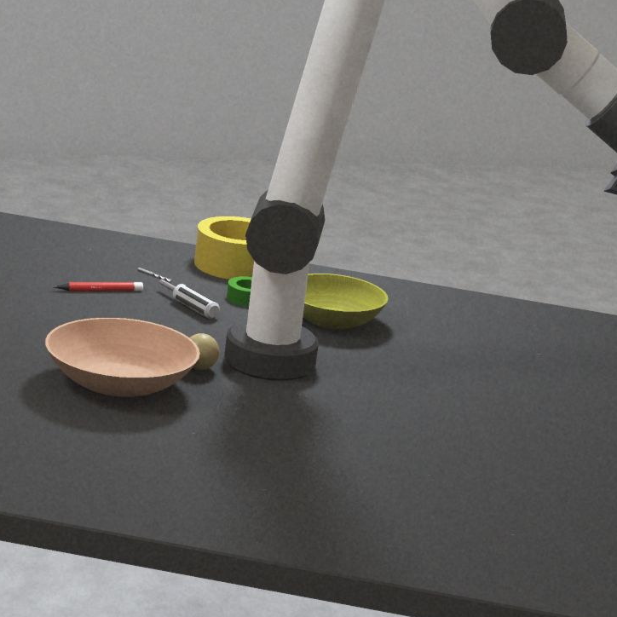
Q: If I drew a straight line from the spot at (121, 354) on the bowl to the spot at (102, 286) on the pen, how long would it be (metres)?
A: 0.21
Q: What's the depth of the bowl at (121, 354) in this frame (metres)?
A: 2.13
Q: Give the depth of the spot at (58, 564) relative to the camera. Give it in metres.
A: 3.29
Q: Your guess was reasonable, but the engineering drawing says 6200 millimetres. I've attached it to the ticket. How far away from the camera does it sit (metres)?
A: 6.2
